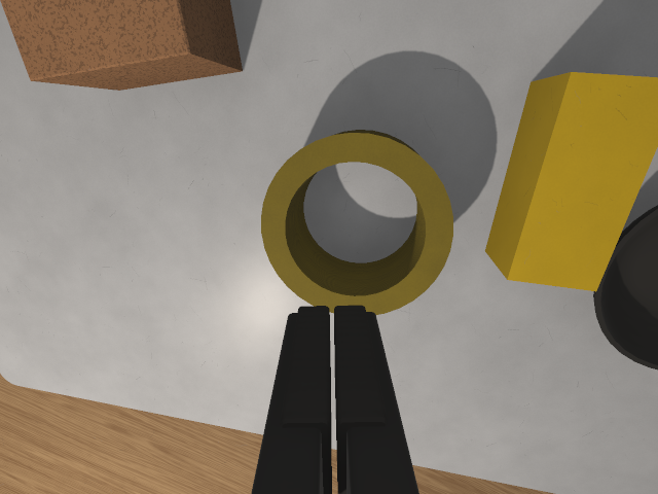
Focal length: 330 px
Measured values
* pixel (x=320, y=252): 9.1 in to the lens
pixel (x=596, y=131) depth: 6 in
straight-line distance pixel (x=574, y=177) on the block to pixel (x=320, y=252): 5.8 in
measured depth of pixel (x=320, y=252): 9.1 in
